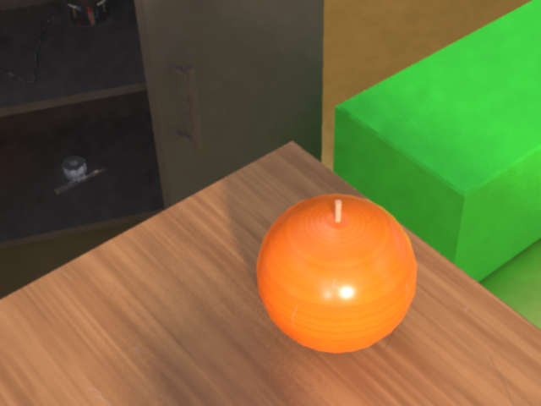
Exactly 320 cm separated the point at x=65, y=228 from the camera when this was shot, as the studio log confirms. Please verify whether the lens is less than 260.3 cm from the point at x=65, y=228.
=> No
